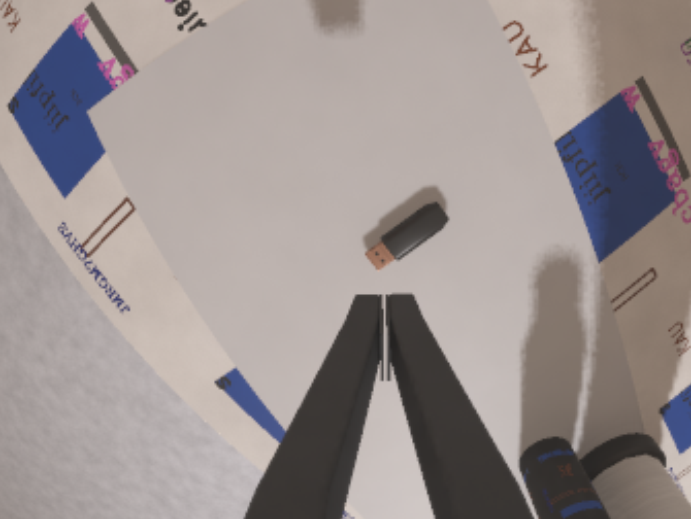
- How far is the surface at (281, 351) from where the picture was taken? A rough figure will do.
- Roughly 11 inches.
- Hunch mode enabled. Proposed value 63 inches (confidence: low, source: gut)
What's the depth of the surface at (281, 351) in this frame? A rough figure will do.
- It's about 11 inches away.
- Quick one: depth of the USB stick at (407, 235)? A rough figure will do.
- Depth: 9 inches.
